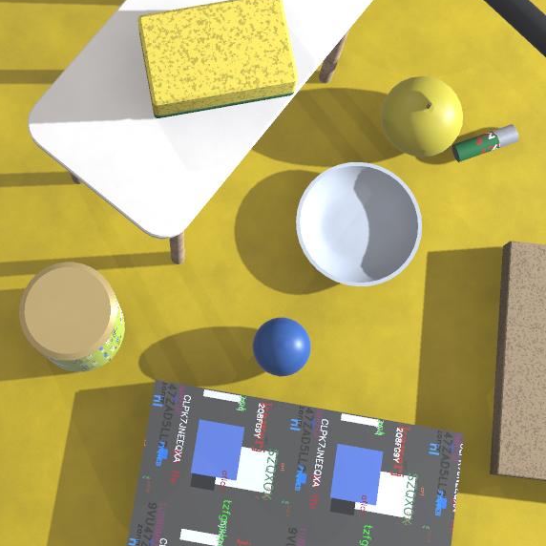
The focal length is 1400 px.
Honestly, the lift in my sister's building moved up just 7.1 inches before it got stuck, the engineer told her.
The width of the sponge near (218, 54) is 3.6 inches.
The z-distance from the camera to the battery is 42.3 inches.
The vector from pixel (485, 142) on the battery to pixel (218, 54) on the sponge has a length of 12.3 inches.
